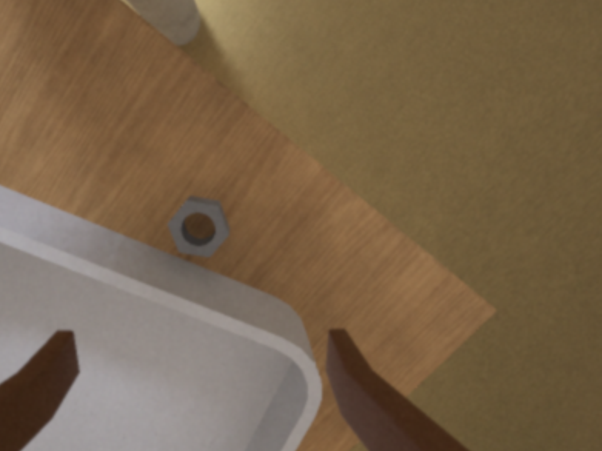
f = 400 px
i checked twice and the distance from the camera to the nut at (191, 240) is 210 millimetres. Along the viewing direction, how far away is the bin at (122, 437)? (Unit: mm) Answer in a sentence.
The distance from the camera to the bin at (122, 437) is 239 millimetres.
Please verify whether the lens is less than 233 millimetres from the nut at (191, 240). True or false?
true
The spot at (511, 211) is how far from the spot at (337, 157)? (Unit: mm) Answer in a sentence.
The vector from the spot at (337, 157) to the spot at (511, 211) has a length of 352 millimetres.
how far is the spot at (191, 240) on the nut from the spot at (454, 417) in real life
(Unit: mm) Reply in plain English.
Straight-line distance, the spot at (191, 240) on the nut to the spot at (454, 417): 937 millimetres.
